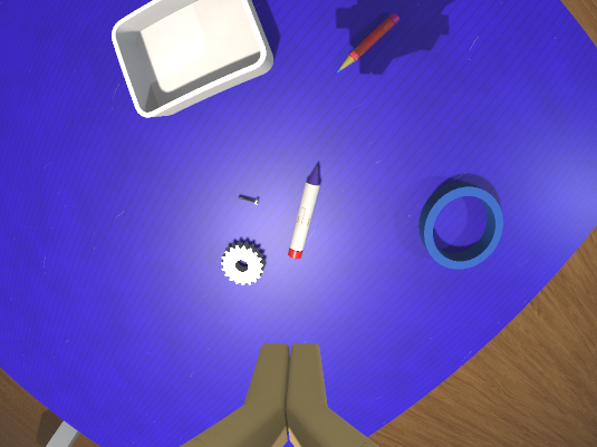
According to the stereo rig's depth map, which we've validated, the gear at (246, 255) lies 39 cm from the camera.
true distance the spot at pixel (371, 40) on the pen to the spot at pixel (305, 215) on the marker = 19 cm.
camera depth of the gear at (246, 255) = 39 cm.
